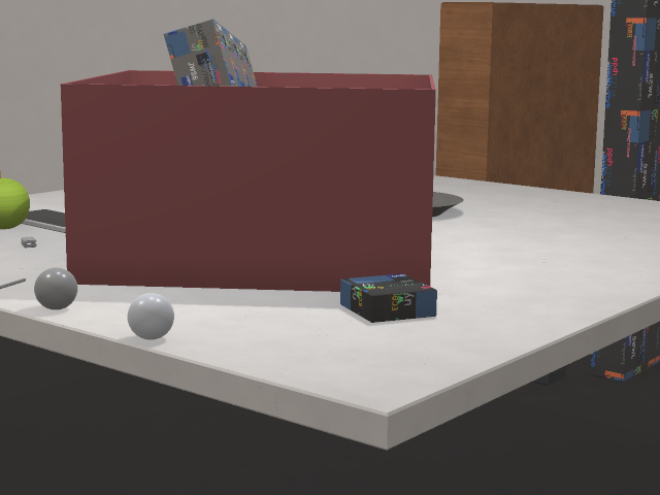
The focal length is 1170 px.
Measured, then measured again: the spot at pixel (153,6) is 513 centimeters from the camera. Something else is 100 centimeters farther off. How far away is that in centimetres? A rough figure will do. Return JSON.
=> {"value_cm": 613}
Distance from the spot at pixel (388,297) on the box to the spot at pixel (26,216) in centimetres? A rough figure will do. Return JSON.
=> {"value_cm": 81}
